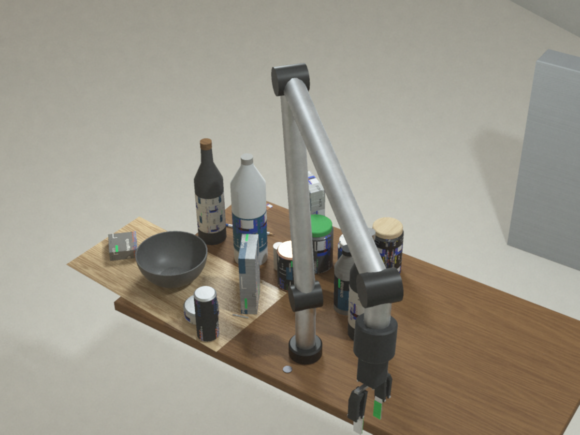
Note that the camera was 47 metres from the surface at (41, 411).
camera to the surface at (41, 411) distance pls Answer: Roughly 3.27 metres. The 47 metres figure must have the wrong number or unit.
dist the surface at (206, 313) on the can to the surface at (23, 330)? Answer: 1.59 metres
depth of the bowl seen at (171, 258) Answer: 2.51 metres
